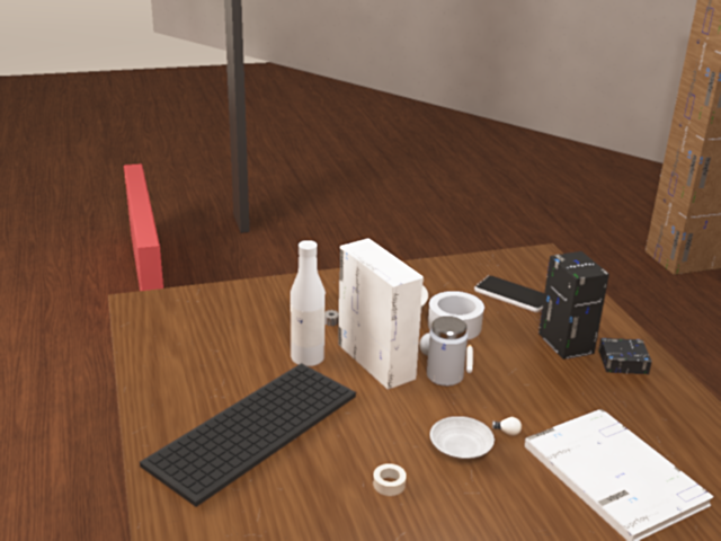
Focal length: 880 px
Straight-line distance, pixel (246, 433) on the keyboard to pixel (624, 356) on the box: 0.7 m.
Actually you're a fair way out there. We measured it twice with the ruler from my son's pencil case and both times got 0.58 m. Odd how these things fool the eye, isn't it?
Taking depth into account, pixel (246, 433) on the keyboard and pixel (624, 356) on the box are 0.58 m apart.
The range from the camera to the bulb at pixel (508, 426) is 1.19 m.
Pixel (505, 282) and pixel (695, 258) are 1.48 m apart.
